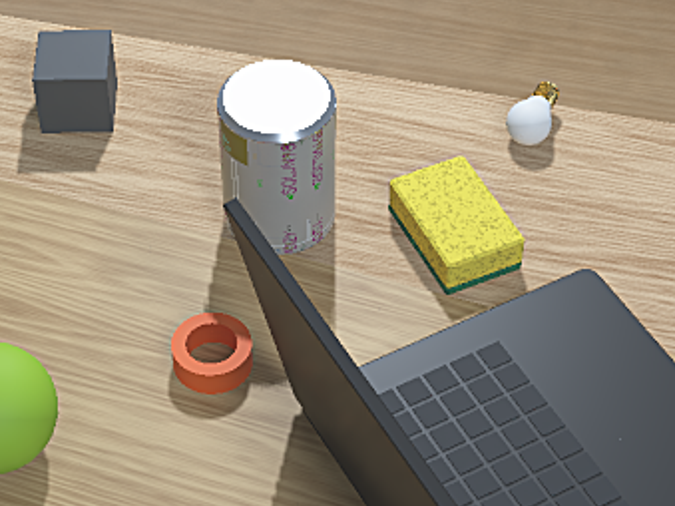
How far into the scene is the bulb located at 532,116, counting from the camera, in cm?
118.9 cm, roughly.
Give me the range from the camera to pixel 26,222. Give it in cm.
Around 115.8 cm.
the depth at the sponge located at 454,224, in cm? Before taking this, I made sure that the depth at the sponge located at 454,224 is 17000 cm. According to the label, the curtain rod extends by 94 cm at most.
I think there's been a mix-up: it looks like 112.2 cm, not 17000 cm.
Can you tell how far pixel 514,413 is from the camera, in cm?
Its depth is about 104 cm.
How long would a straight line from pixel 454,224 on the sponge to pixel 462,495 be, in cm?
Approximately 19.9 cm.
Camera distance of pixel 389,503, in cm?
I'd say 91.4 cm.
